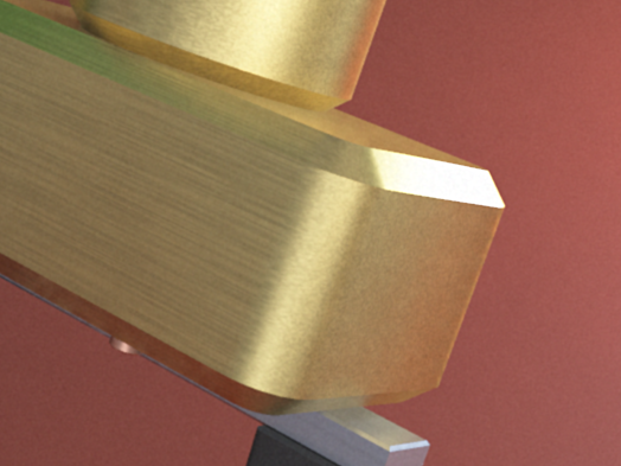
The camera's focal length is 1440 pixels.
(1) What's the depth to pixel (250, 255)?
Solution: Approximately 7.2 inches
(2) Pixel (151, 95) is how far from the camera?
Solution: Approximately 7.6 inches
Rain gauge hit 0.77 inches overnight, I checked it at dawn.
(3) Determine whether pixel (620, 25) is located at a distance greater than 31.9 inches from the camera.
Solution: Yes
